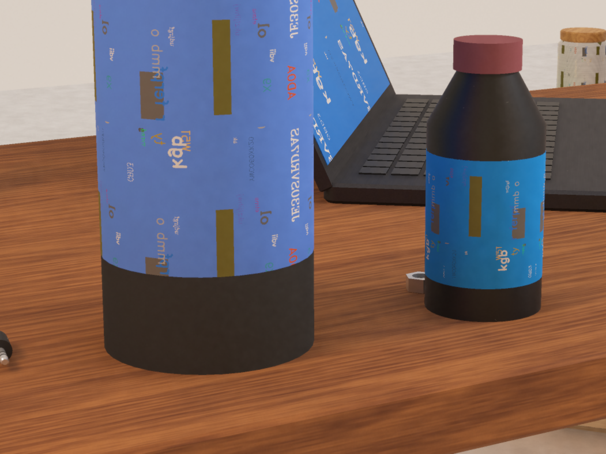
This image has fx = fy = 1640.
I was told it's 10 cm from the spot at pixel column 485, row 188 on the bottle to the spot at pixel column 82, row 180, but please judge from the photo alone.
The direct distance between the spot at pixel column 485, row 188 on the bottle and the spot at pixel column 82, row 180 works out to 36.9 cm.
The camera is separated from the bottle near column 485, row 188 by 69.7 cm.
